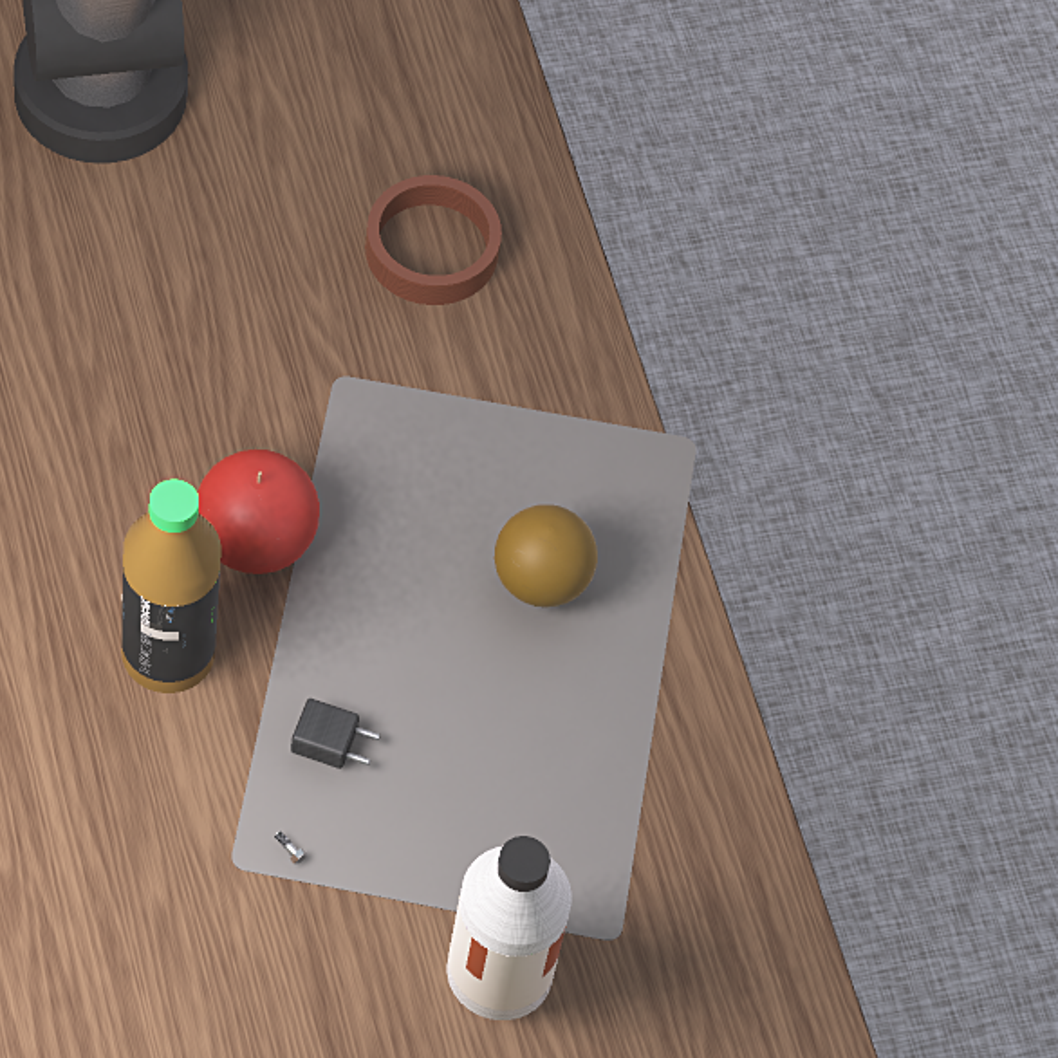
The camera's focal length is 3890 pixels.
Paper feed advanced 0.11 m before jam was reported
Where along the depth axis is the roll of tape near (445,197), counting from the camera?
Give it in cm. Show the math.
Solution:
Physical span ≈ 9.1 cm
Edges: (366, 230), (498, 249)
Span in pixels = √((498 − 366)² + (249 − 230)²) = 133 px
Distance from the camera = focal length × physical span / span in pixels = 3890 × 9.1 / 133 = 266.2 cm
